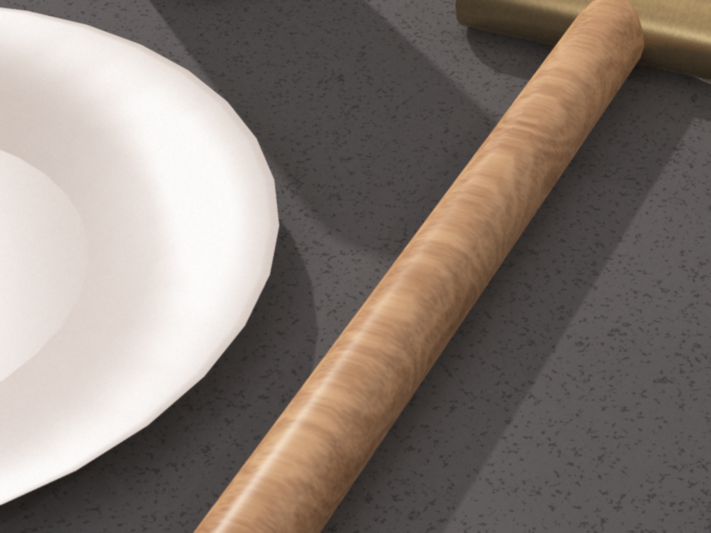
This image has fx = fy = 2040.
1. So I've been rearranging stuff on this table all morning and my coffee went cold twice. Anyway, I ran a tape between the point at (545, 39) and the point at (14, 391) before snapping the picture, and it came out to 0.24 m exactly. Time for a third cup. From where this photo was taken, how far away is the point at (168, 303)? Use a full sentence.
The scene depth at the point at (168, 303) is 0.569 m.
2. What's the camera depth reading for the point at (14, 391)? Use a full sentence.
The camera is separated from the point at (14, 391) by 0.549 m.
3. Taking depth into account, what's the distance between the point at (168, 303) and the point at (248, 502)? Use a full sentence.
The Euclidean distance from the point at (168, 303) to the point at (248, 502) measures 0.099 m.
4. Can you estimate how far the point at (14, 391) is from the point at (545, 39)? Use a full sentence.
The segment joining the point at (545, 39) and the point at (14, 391) has a length of 0.24 m.
